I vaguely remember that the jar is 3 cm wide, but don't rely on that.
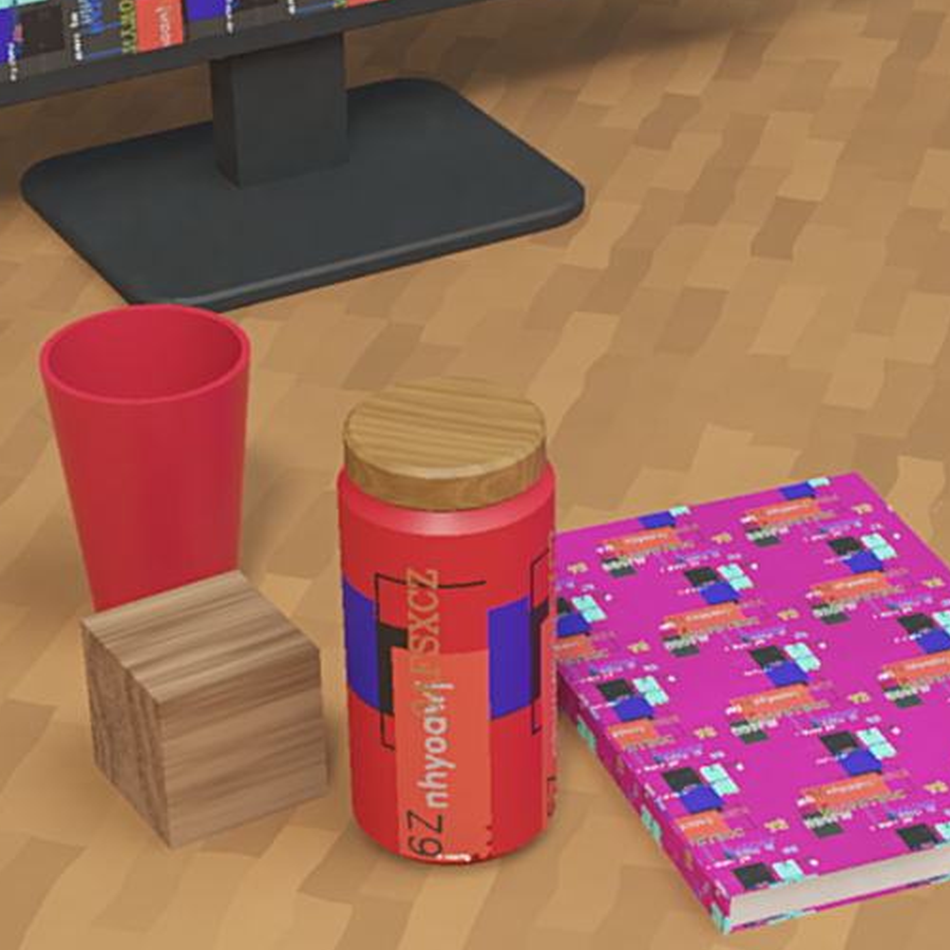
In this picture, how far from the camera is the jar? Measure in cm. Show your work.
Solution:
Actual span ≈ 6.5 cm
Edges: (344, 624), (555, 618)
Apparent span = √((555 - 344)² + (624 - 618)²) = 211 px
Focal length ≈ 3200 px
Distance = focal length × actual span / apparent span = 3200 × 6.5 / 211 = 98.6 cm
